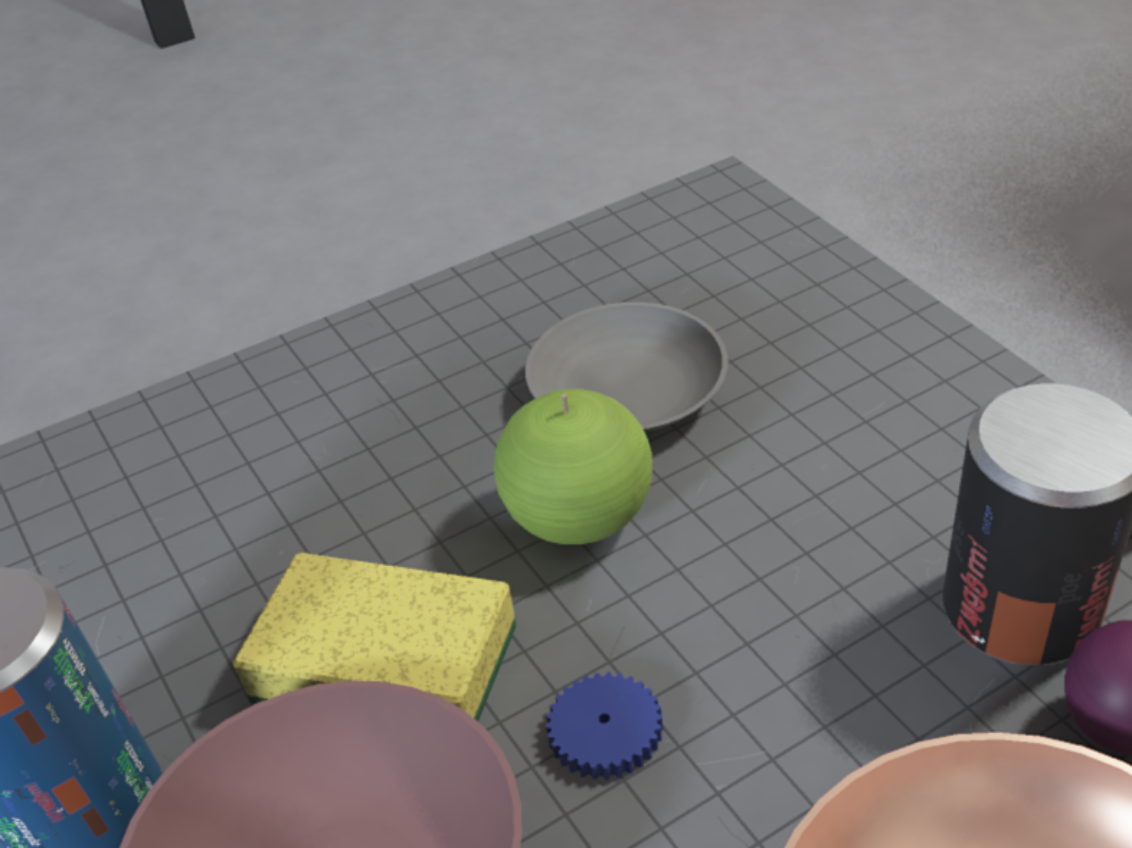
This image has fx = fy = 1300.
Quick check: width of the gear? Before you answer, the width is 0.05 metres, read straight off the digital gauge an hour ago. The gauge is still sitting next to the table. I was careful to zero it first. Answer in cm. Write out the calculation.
Physical size ≈ 5.0 cm (as stated)
No estimate is needed, so the answer is 5.0 cm.
